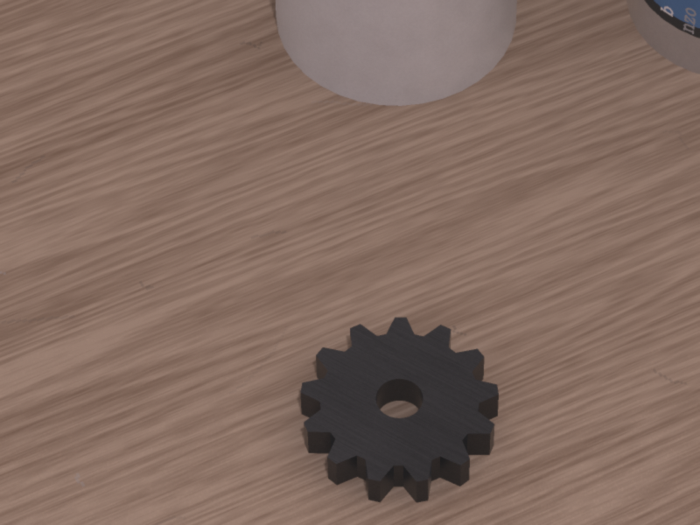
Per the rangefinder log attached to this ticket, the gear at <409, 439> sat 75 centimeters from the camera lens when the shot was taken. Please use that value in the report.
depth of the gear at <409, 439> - 75 centimeters.
